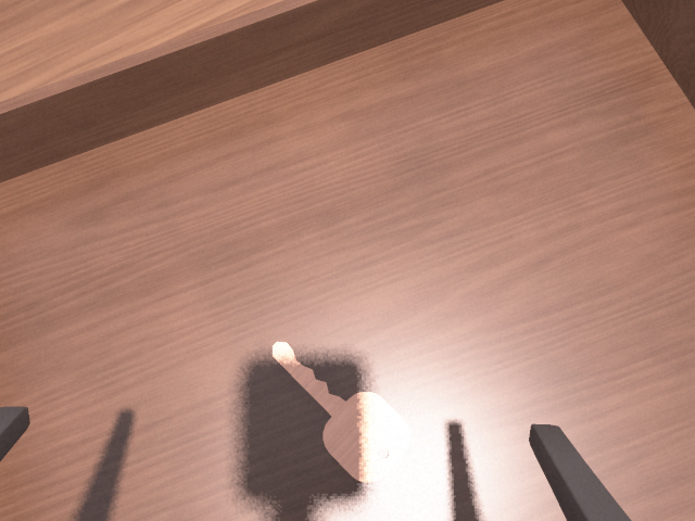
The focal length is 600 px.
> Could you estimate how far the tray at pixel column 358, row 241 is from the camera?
Around 24 cm
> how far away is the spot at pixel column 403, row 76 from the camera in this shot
Around 26.2 cm
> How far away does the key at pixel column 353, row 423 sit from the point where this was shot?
Around 21.5 cm
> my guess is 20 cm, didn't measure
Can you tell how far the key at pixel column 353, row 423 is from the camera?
Around 21.5 cm
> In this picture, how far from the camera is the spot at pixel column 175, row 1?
Around 28.3 cm
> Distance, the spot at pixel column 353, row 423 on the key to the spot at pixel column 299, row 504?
Around 3.3 cm
